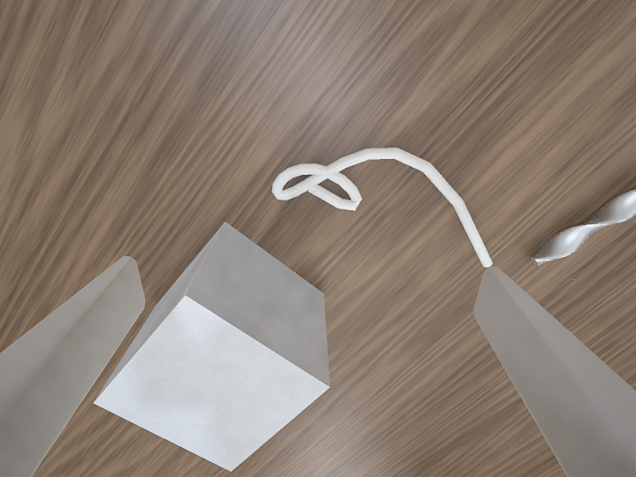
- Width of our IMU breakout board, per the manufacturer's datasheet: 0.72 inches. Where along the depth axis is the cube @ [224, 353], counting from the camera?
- About 5 inches.
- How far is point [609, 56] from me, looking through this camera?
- About 6 inches.
